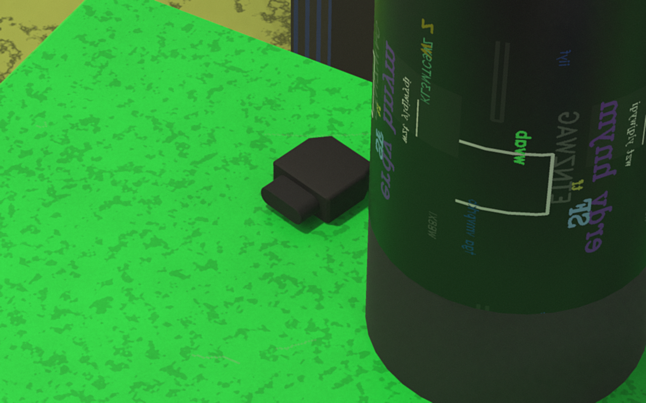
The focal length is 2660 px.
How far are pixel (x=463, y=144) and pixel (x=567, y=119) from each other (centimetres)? about 2.6 cm
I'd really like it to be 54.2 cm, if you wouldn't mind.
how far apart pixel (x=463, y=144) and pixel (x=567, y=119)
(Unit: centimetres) about 2.6 cm
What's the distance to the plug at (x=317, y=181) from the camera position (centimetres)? about 73.6 cm
